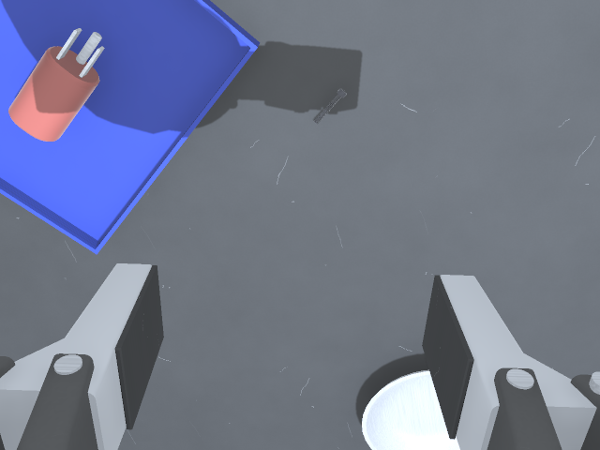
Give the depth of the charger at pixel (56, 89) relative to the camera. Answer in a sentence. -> In camera coordinates, the charger at pixel (56, 89) has a depth of 0.268 m.
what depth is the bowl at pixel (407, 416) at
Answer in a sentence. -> The depth at the bowl at pixel (407, 416) is 0.402 m.
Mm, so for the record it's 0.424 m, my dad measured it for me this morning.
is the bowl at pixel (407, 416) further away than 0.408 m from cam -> yes
